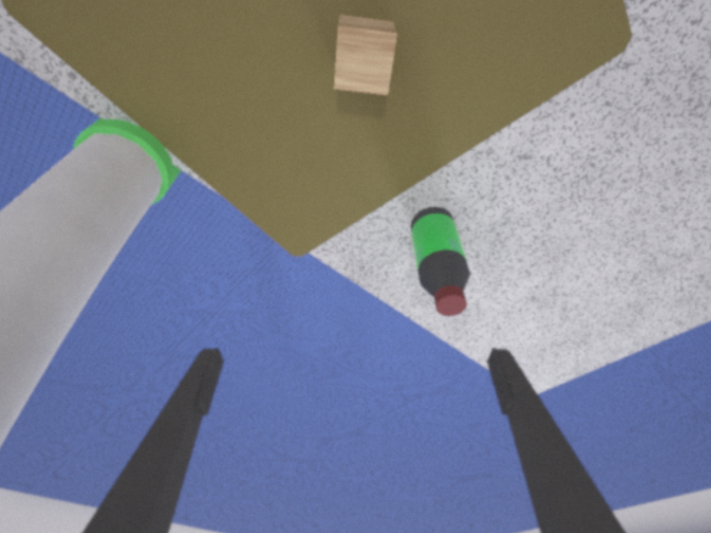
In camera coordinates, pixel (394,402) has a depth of 223.2cm.
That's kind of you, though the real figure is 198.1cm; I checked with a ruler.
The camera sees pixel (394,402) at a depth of 198.1cm.
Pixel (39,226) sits 23.6cm from the camera.
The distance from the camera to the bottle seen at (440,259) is 33.7cm.
